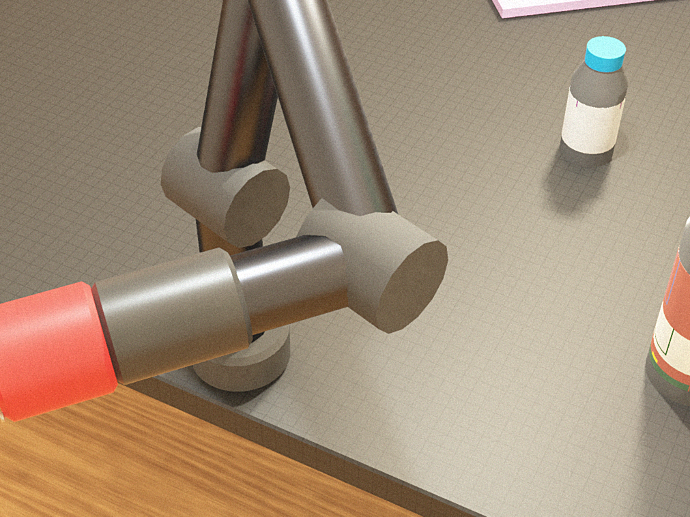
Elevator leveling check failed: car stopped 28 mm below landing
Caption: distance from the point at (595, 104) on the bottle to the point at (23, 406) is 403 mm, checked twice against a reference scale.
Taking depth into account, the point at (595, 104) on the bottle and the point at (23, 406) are 403 mm apart.
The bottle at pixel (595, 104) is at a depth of 667 mm.
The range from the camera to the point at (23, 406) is 385 mm.
